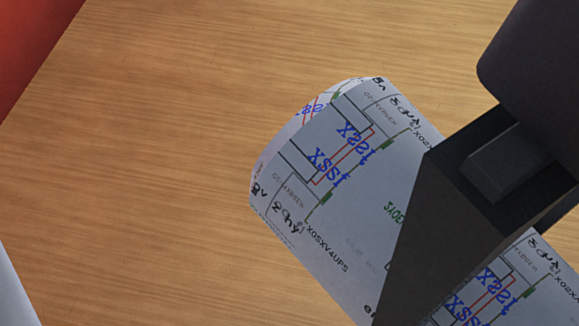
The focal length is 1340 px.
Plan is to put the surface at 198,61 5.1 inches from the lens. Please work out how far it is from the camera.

35.2 inches.

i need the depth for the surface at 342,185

15.9 inches.

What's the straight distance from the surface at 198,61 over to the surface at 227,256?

7 inches.

